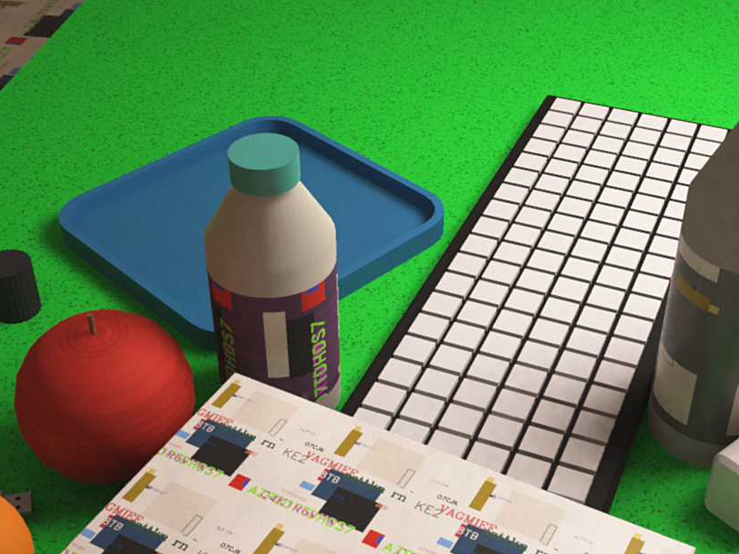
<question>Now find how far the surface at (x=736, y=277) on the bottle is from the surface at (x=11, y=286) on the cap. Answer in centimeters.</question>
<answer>~35.9 cm</answer>
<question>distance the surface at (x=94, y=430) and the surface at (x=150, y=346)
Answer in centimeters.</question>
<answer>~4.3 cm</answer>
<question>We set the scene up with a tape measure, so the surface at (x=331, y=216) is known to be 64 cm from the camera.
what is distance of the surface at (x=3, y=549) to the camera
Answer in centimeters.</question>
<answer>~40.4 cm</answer>
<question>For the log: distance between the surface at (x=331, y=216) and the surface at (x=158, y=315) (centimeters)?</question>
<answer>~11.7 cm</answer>
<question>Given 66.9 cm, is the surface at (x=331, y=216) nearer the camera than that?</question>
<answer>Yes</answer>
